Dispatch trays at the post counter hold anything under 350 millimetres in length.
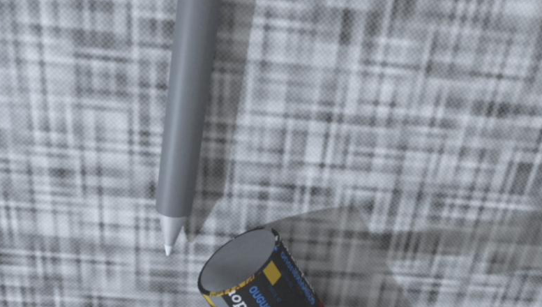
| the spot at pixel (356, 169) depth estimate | 154 millimetres |
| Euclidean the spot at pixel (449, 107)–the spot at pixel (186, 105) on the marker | 89 millimetres |
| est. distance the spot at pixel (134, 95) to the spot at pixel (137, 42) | 18 millimetres |
